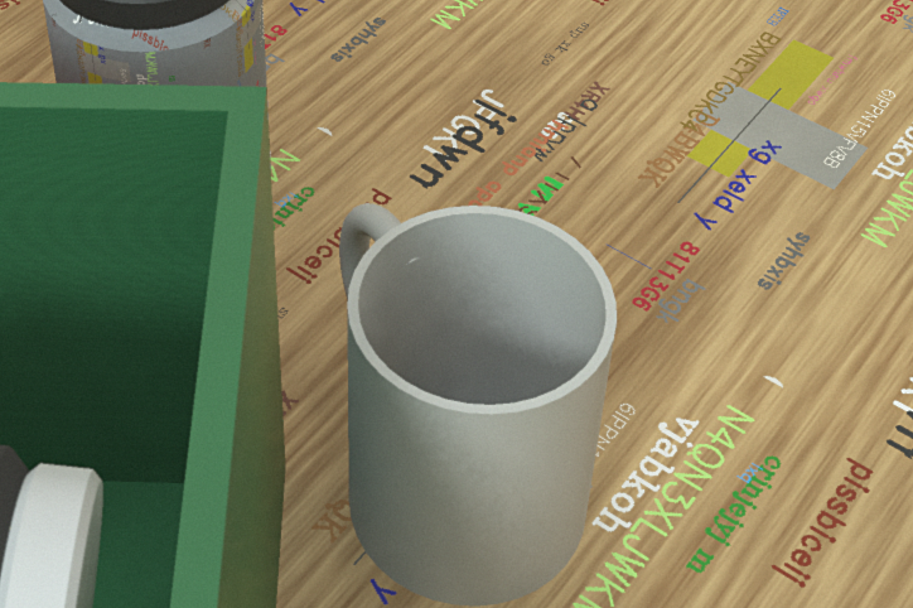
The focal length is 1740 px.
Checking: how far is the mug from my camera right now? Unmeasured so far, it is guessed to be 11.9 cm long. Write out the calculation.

Real size ≈ 12.2 cm
Endpoints: (477, 206), (477, 604)
Size in the image = 604 - 206 = 398 px
Distance = focal length × real size / size in the image = 1740 × 12.2 / 398 = 53.3 cm
